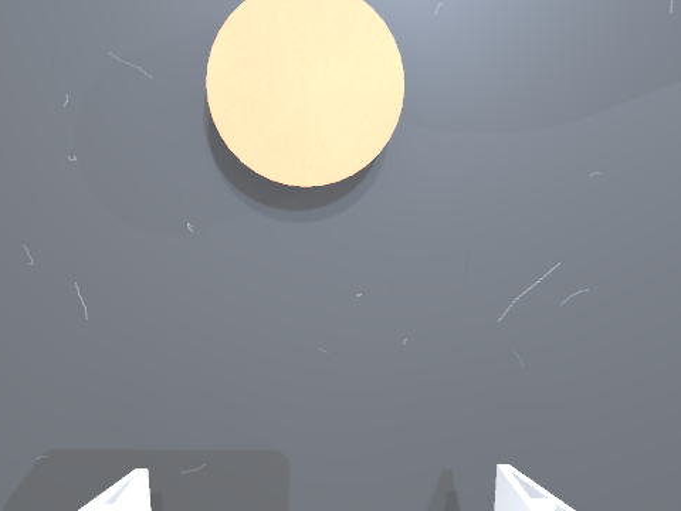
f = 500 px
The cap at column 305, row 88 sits 11.3 cm from the camera.
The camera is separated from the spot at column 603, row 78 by 12.8 cm.
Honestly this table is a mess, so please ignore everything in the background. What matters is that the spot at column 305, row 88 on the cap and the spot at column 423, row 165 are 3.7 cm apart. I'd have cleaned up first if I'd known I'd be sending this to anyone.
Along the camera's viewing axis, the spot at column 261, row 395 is 13.9 cm out.
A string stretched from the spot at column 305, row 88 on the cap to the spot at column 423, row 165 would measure 3.7 cm.
